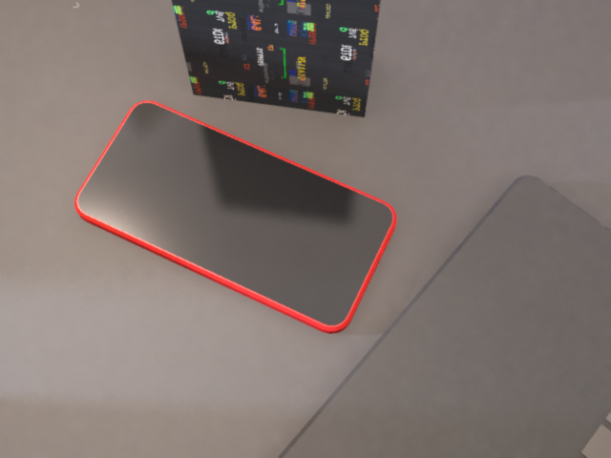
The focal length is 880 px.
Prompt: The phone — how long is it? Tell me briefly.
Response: Looks like 5.8 inches.

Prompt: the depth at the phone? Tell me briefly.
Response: Roughly 16.9 inches.

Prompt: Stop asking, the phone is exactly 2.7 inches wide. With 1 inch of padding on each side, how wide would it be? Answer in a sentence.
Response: Going by the figure you gave, it's 4.7 inches.

